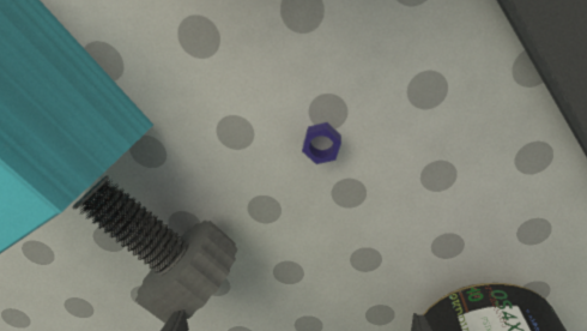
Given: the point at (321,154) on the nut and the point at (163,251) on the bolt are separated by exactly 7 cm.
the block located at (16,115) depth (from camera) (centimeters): 11
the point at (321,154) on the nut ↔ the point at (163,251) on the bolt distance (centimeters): 7
